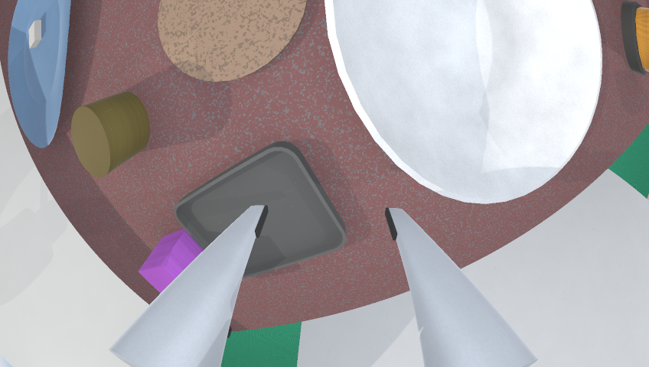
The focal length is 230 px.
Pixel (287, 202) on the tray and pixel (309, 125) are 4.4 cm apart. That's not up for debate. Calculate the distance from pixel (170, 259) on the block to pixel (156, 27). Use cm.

13.5 cm

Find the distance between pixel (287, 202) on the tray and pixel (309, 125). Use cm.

4.4 cm

